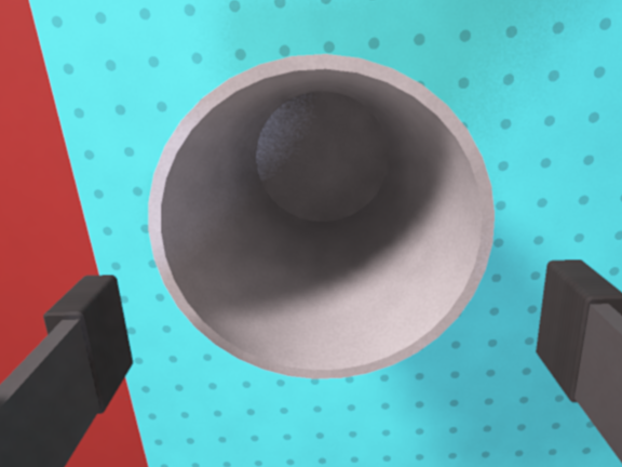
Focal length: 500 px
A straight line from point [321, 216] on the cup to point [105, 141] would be 4 in long.
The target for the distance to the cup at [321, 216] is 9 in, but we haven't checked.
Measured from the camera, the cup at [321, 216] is 8 in away.
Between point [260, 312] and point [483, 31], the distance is 5 in.
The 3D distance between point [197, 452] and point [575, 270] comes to 9 in.
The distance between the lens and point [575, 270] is 4 in.
